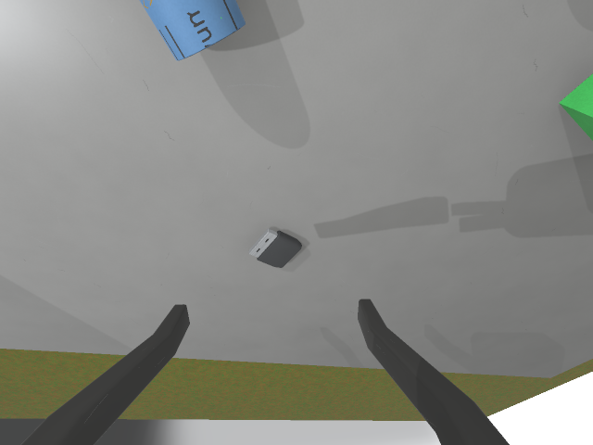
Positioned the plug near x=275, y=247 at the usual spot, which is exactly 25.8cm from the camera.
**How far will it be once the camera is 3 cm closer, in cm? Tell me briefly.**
It works out to 22.8 cm.

